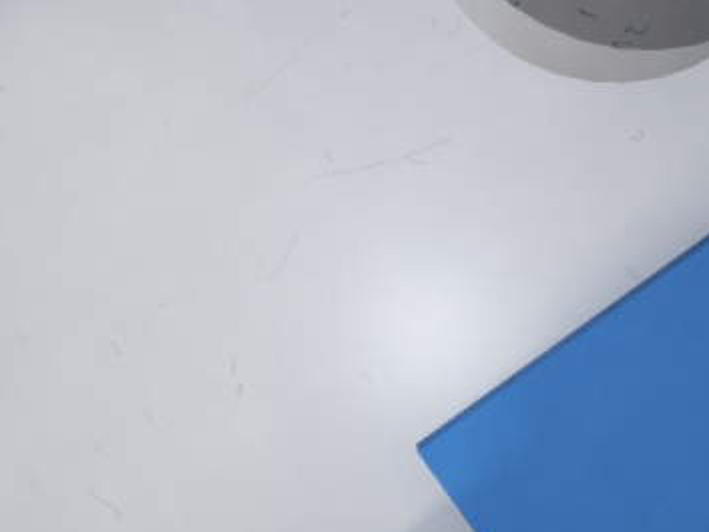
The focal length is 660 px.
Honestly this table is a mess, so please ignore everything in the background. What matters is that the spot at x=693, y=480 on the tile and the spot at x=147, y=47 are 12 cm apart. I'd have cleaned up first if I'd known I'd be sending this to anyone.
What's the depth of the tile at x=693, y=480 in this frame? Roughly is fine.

10 cm

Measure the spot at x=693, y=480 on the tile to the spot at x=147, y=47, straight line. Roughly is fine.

12 cm

